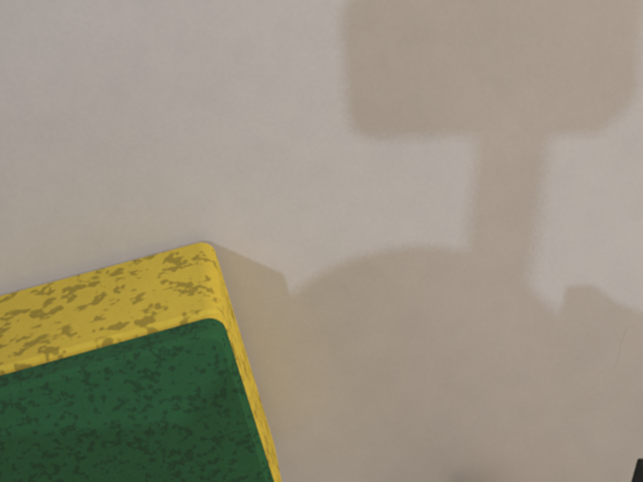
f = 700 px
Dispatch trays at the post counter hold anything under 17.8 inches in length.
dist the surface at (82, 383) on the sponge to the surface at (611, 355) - 5.4 inches
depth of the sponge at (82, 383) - 4.5 inches
